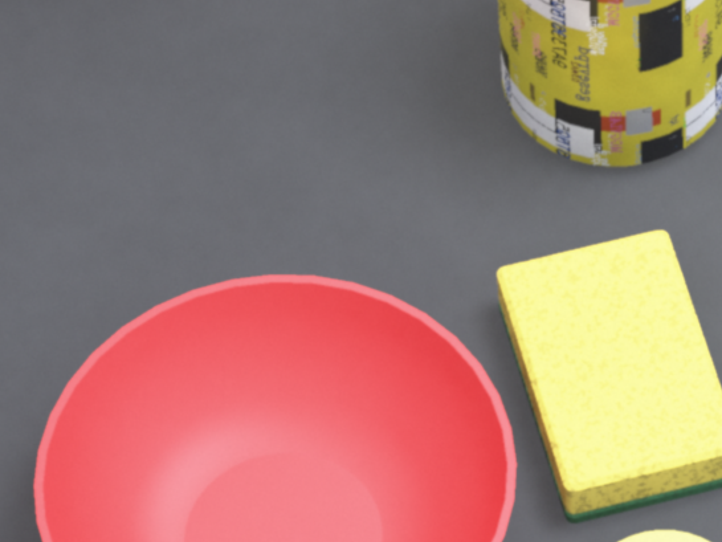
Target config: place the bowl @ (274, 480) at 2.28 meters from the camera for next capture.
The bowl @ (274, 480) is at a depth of 1.9 meters.
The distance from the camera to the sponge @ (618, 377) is 1.89 meters.
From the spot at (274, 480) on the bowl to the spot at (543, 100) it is 0.18 meters.
